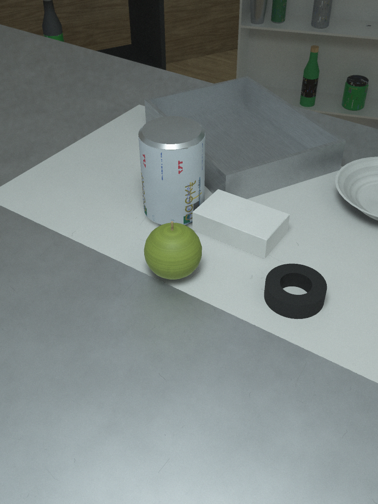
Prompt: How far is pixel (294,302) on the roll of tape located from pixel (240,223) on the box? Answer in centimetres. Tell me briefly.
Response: Approximately 12.4 centimetres.

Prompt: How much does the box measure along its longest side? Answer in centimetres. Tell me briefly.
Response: Around 10.1 centimetres, longest side.

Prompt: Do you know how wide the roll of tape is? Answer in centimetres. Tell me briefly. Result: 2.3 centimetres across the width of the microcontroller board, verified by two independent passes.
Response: I'd say 5.9 centimetres.

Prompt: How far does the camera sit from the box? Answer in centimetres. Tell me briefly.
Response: I'd say 61.7 centimetres.

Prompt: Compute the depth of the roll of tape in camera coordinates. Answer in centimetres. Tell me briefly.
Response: Its depth is about 53.4 centimetres.

